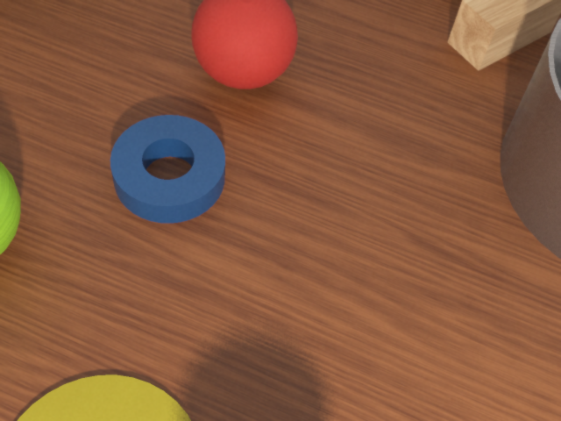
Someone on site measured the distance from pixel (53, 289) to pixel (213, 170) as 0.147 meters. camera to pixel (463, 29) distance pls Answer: Around 0.685 meters.
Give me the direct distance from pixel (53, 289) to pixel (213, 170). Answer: 0.147 meters.
